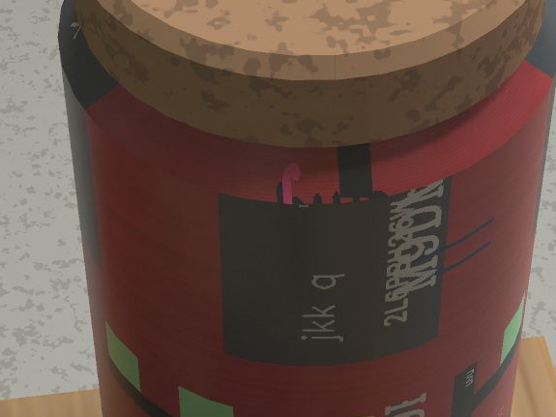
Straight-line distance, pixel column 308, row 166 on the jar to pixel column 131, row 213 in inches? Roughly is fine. 1
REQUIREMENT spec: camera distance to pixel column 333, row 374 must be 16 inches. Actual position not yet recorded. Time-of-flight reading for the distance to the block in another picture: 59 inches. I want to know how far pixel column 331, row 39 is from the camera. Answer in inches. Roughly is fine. 9
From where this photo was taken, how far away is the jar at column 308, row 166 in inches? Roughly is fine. 9
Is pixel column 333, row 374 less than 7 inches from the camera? No.
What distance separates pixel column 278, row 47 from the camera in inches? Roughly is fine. 9
